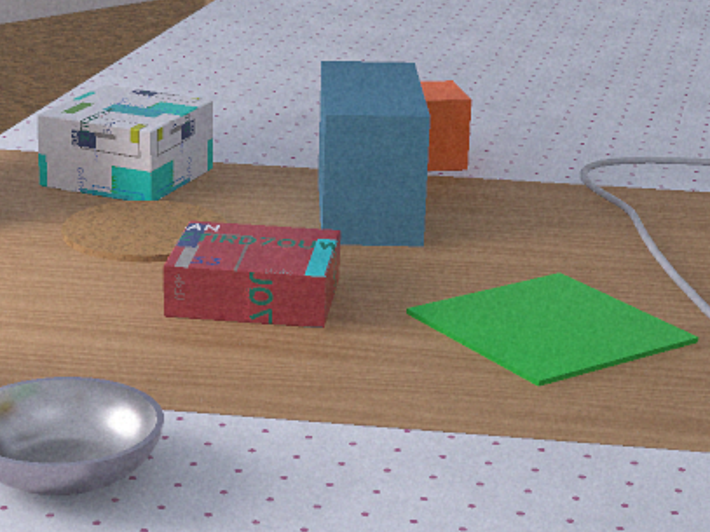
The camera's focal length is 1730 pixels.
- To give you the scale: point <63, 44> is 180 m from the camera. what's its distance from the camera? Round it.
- I think there's been a mix-up: it looks like 180 inches, not 180 m.
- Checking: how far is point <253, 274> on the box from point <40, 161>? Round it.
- approx. 10 inches
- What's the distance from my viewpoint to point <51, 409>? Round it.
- approx. 29 inches
